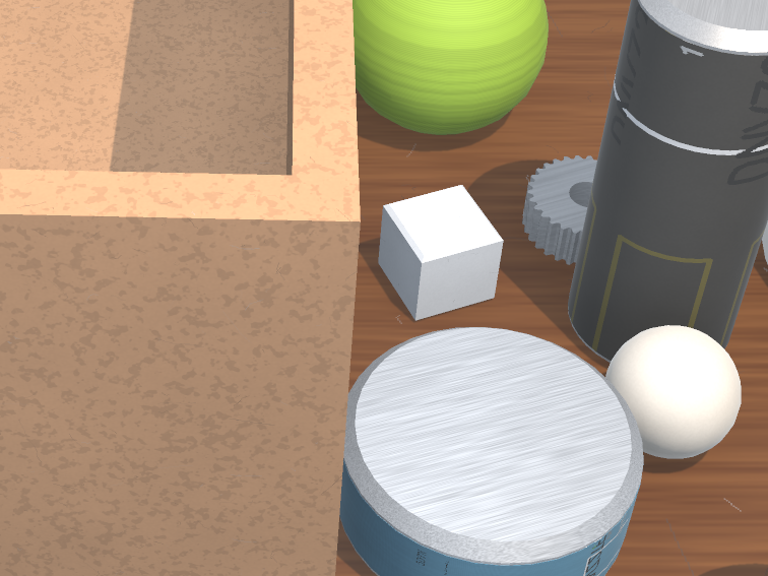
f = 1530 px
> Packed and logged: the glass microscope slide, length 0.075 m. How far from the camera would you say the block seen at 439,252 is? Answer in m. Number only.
0.49
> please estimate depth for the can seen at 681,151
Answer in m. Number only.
0.42
